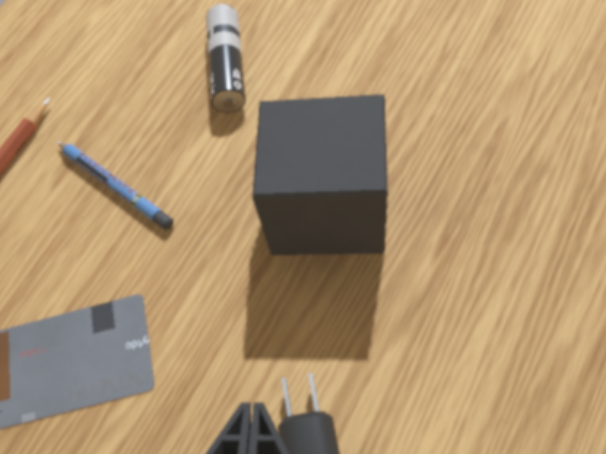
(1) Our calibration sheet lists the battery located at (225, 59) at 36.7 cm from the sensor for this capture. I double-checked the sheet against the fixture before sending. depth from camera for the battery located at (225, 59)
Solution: 36.7 cm.
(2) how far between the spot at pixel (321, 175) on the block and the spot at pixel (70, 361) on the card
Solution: About 16.2 cm.
